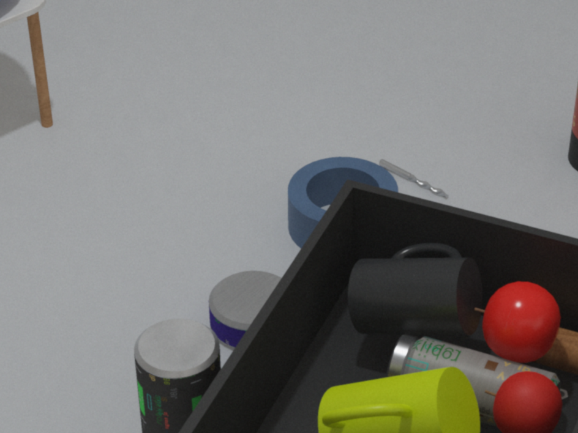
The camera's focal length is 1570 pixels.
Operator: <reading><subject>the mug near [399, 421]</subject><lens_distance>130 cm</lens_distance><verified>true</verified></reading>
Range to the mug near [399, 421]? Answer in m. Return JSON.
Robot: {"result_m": 1.3}
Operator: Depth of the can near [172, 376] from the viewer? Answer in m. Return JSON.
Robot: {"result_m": 1.37}
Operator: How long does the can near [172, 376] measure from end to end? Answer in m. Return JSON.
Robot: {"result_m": 0.1}
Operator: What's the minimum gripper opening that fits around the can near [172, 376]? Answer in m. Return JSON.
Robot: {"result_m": 0.07}
